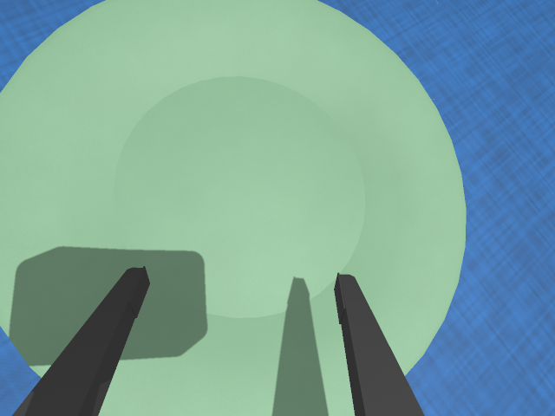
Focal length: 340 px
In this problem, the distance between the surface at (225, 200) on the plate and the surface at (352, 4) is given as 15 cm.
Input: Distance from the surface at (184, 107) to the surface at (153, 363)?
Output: About 11.6 cm.
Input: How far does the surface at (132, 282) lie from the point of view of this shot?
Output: About 11.3 cm.
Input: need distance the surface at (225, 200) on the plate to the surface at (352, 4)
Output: 15 cm.
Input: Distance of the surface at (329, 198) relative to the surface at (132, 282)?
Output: About 9.9 cm.
